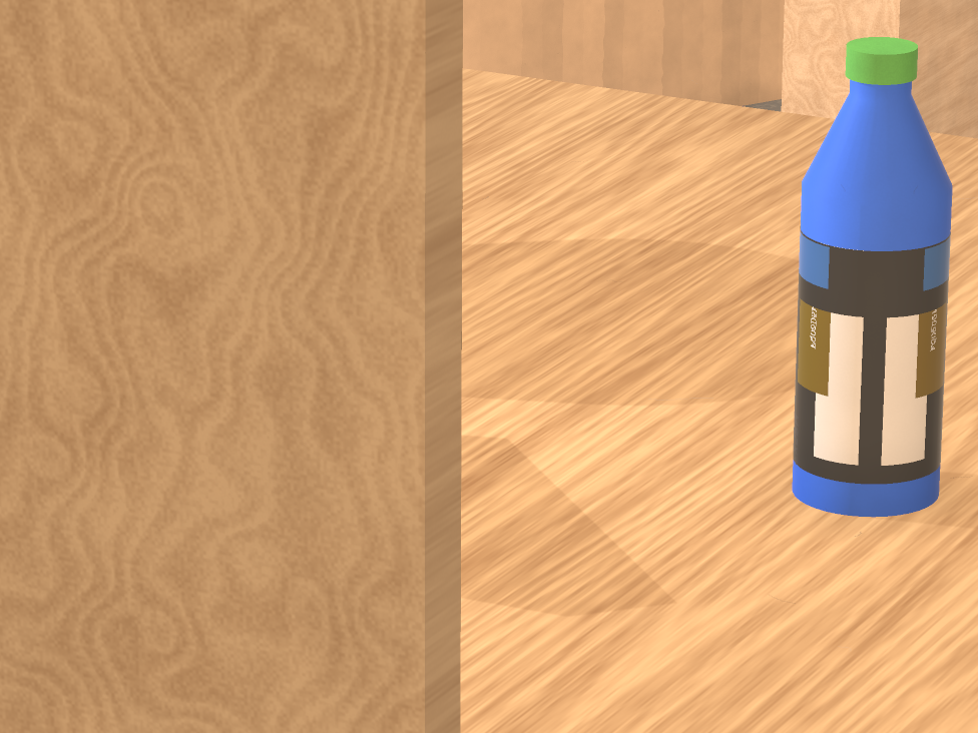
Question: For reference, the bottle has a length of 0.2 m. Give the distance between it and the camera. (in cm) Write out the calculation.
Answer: Physical span ≈ 20.0 cm, as given
Edges: (864, 516), (883, 37)
Apparent span = √((883 − 864)² + (516 − 37)²) = 479 px
Focal length ≈ 4300 px
Depth = focal length × physical span / apparent span = 4300 × 20.0 / 479 = 179.5 cm
